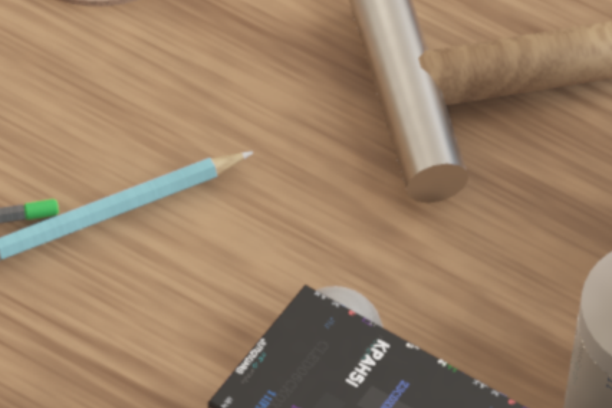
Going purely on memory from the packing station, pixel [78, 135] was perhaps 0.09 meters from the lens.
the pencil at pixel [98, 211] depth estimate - 1.6 meters.
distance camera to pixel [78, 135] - 1.63 meters.
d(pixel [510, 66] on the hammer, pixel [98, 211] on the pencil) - 0.19 meters.
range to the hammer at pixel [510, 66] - 1.63 meters.
